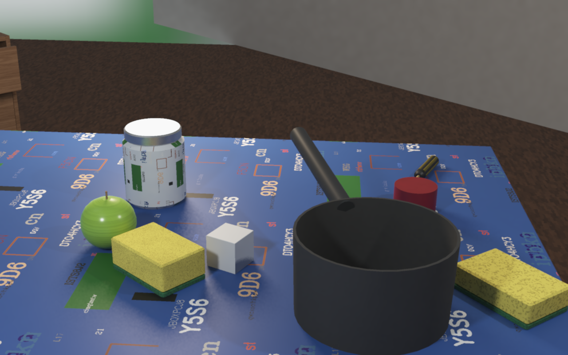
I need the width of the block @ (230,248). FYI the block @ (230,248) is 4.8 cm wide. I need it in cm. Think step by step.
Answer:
True size: about 4.8 cm (your figure)
Answer: 4.8 cm
